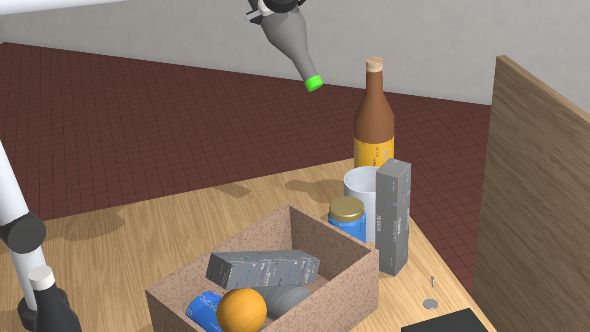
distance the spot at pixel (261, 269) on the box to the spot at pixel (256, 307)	5.8 cm
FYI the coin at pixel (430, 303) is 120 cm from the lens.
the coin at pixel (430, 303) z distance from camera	120 cm
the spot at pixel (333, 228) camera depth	119.2 cm
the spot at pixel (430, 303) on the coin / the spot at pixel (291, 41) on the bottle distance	52.1 cm
